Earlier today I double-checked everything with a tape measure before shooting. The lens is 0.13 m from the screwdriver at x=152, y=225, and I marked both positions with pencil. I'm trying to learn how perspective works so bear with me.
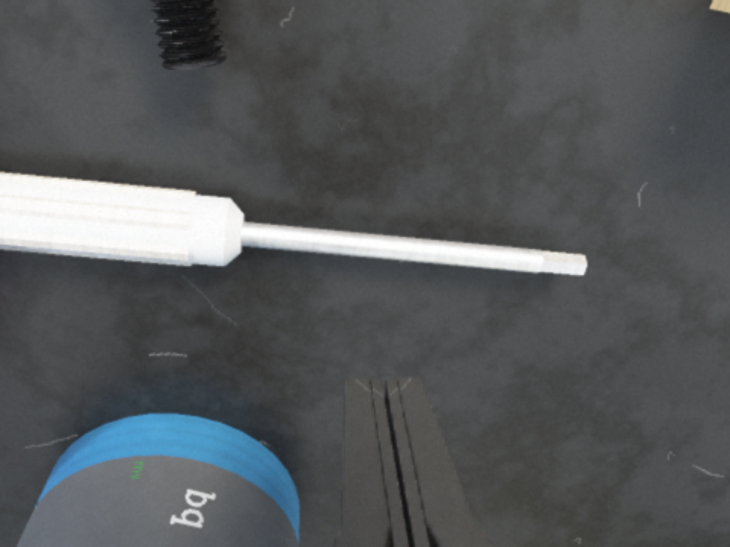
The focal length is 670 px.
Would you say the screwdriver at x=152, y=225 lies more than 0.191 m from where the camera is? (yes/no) No.
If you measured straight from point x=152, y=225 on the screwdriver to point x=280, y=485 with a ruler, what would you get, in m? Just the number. 0.081
